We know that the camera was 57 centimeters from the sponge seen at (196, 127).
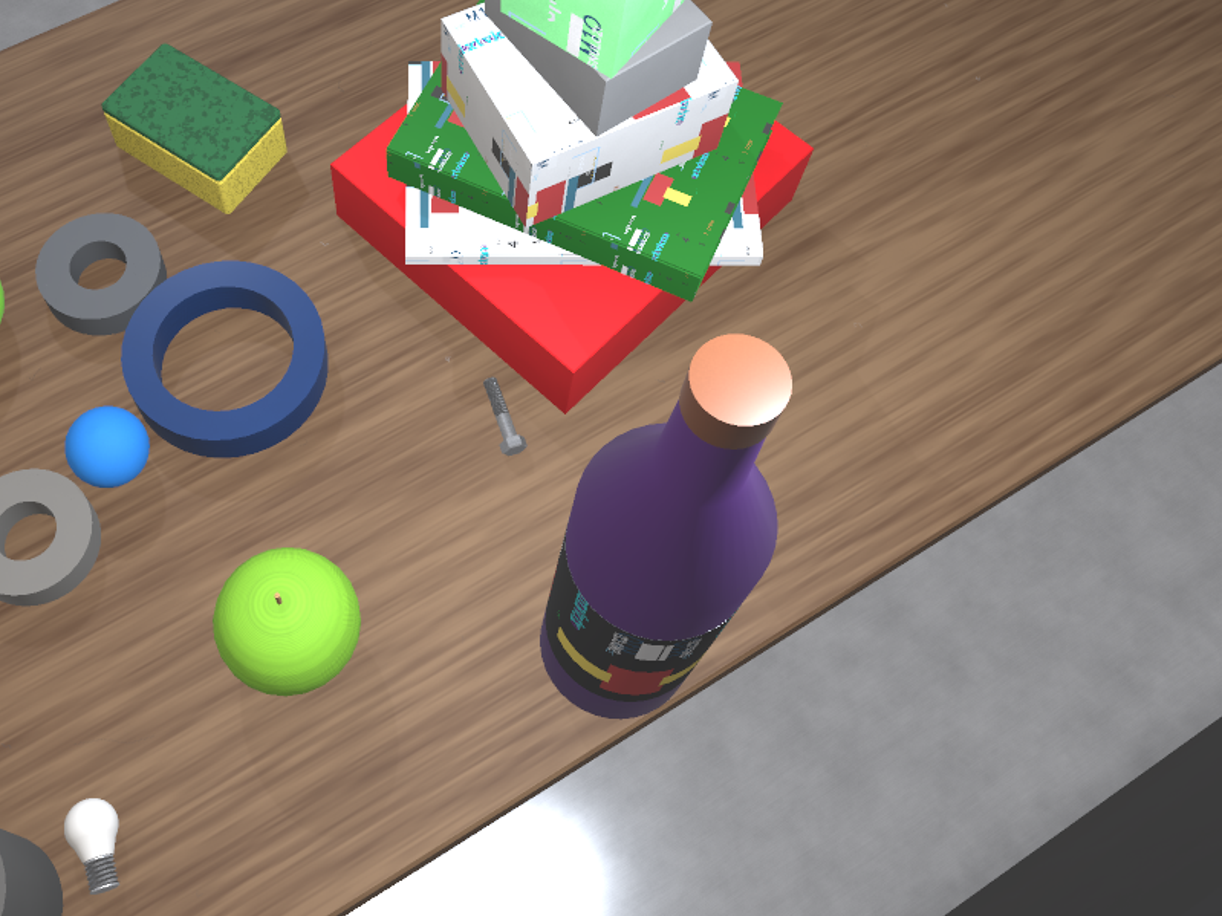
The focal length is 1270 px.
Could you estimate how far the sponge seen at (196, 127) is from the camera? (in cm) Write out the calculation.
Distance ≈ 57.0 cm (given)
There's nothing to calculate: the depth is 57.0 cm.
